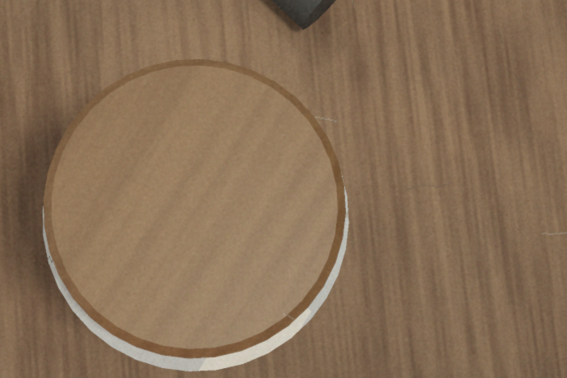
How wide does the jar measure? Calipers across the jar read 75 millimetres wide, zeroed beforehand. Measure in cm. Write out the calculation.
Physical size = 7.5 cm (given)
There's nothing to calculate: the width is 7.5 cm.
